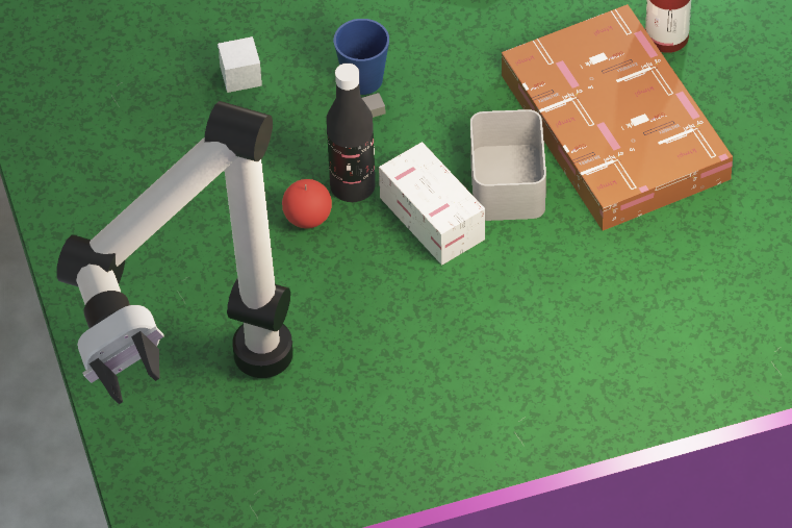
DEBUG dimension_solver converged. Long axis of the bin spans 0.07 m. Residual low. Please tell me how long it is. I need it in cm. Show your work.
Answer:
Physical size = 7.0 cm (as stated)
There's nothing to calculate: the length is 7.0 cm.
